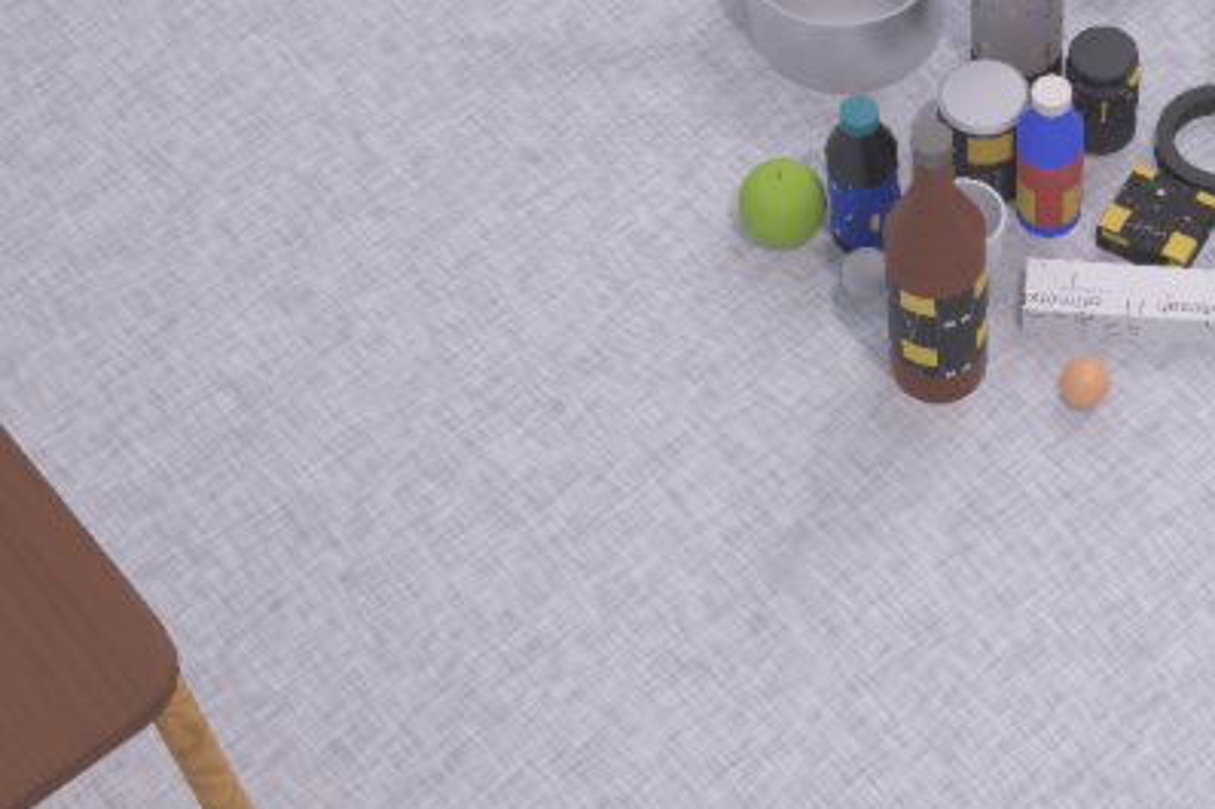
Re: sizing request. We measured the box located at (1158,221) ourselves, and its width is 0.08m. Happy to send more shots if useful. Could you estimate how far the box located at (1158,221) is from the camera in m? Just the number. 2.48
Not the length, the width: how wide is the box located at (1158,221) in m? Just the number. 0.08
